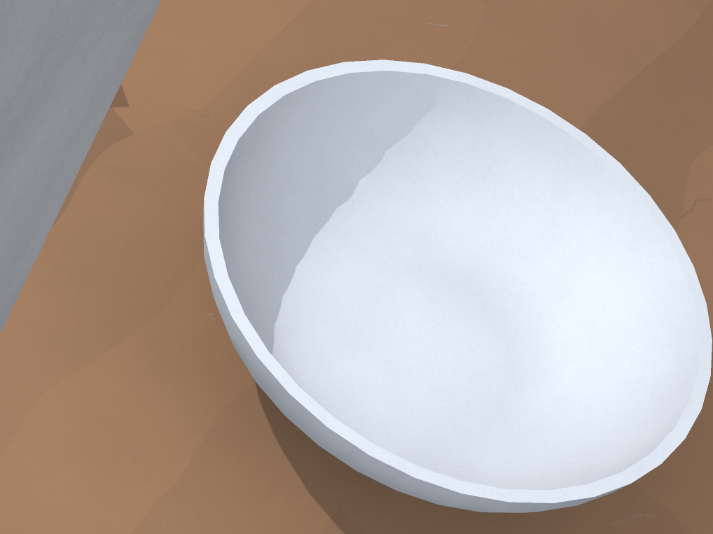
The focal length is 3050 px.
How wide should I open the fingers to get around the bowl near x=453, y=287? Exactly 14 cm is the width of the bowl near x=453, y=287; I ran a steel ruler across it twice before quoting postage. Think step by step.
Physical size ≈ 14.0 cm (given)
No estimate is needed, so the answer is 14.0 cm.
